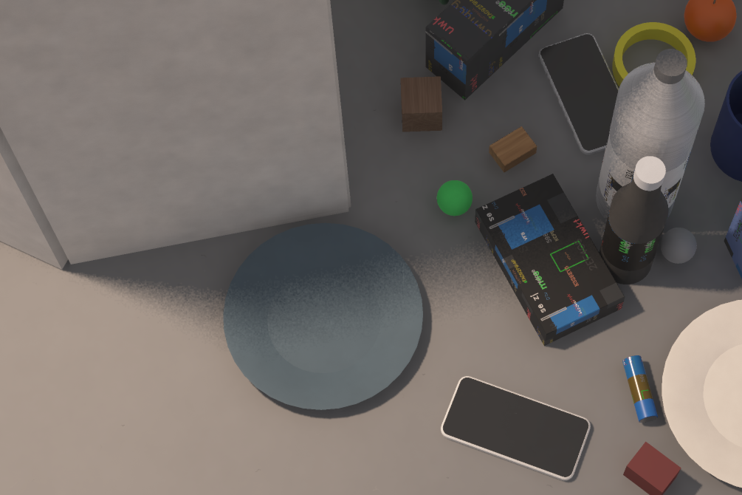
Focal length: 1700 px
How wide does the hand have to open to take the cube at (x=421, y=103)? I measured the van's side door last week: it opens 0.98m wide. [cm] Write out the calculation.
Distance: about 190.7 cm
Endpoints: (402, 104), (442, 103)
Span in the image = sqrt((442 - 402)^2 + (104 - 103)^2) = 40 px
Physical span = distance * span in the image / focal length = 190.7 * 40 / 1700 = 4.5 cm
